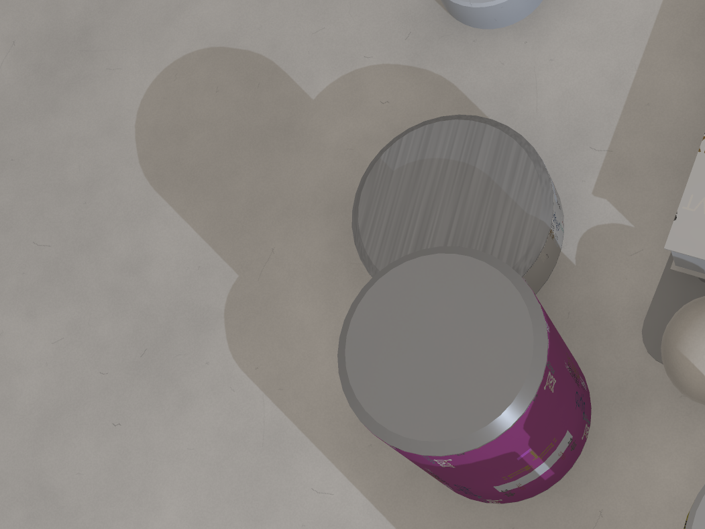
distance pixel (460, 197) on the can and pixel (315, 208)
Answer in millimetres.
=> 84
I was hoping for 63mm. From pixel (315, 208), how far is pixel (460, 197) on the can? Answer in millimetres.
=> 84
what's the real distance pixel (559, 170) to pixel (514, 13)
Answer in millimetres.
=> 75
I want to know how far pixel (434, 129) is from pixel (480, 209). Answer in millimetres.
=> 42
